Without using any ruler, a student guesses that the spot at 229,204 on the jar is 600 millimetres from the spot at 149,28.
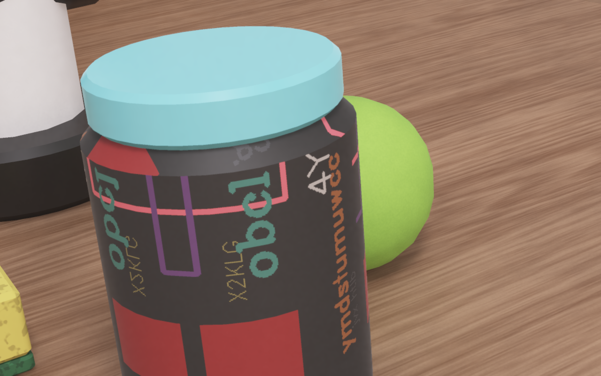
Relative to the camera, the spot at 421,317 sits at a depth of 355 millimetres.
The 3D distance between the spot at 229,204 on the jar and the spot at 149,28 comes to 610 millimetres.
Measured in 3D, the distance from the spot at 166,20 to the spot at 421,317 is 560 millimetres.
